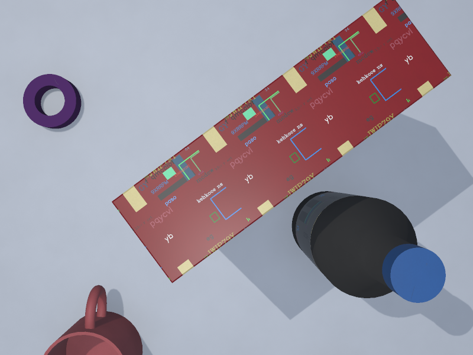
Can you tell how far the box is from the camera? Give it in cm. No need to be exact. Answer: approx. 31 centimeters
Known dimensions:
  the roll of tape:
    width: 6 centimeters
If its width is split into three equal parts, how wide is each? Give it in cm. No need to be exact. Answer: 2 centimeters
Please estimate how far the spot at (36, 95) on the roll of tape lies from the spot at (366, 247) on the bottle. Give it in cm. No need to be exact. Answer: approx. 40 centimeters
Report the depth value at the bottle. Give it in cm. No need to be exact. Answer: approx. 36 centimeters
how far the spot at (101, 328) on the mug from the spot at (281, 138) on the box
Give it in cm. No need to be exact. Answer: approx. 32 centimeters
